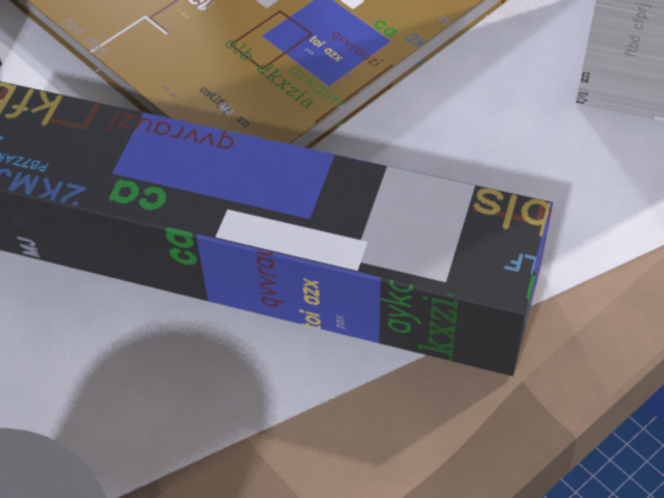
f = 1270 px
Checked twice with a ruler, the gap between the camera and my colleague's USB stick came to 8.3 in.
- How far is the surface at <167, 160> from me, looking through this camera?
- 15.9 in
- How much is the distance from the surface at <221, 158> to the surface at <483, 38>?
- 5.2 in
